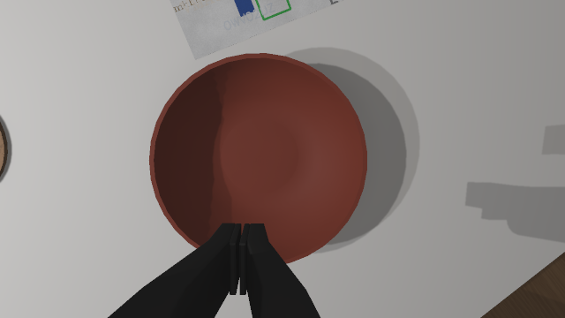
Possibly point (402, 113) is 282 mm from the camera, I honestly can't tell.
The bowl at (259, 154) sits 283 mm from the camera.
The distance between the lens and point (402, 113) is 289 mm.
